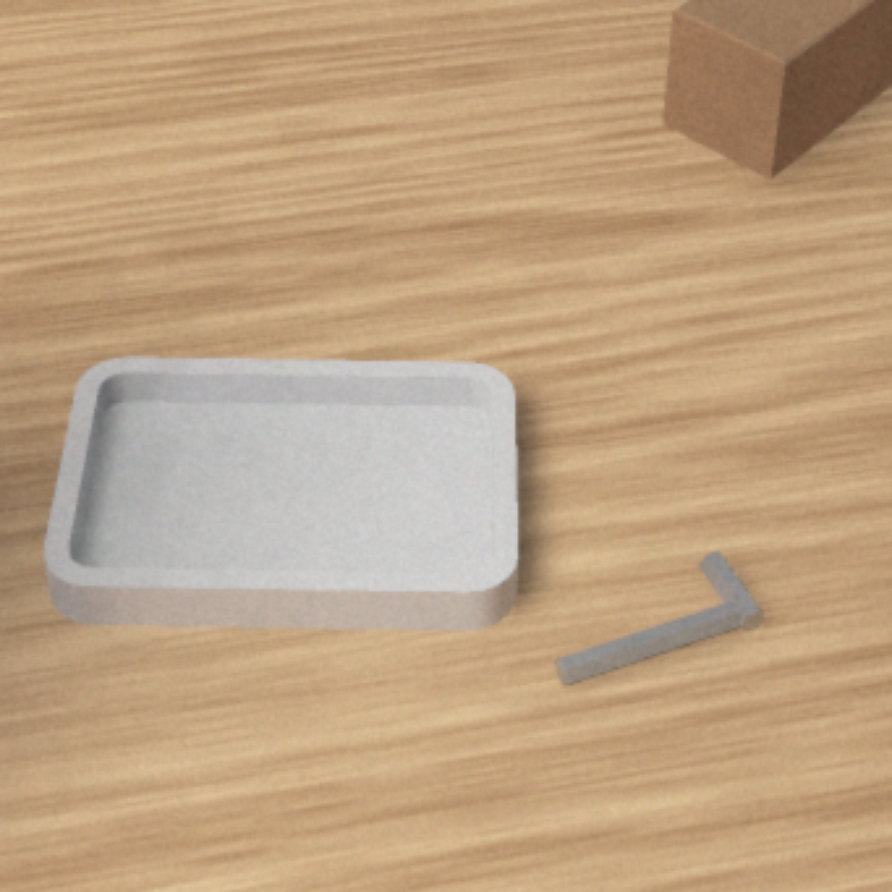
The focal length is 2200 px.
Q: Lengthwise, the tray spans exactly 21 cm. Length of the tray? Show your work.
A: Physical span = 21.0 cm (as stated)
There's nothing to calculate: the length is 21.0 cm.
